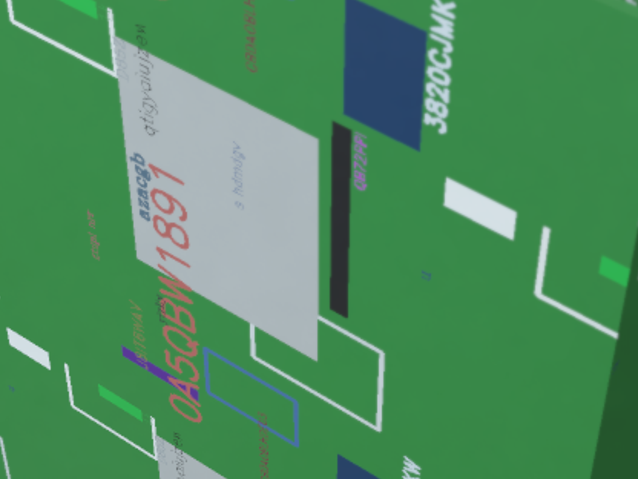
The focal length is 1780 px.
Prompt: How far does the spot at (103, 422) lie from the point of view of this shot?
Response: 31.8 cm

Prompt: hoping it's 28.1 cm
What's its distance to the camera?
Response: 31.8 cm

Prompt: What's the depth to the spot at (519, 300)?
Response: 22.4 cm

